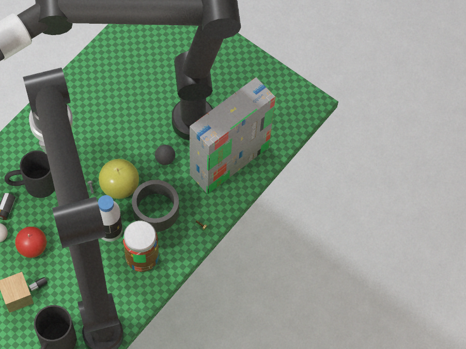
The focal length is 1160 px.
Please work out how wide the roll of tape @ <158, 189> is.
0.09 metres
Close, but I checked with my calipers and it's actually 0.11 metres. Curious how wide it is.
0.11 metres
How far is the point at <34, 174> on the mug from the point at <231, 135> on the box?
0.53 metres
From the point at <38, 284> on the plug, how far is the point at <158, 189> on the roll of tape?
0.37 metres
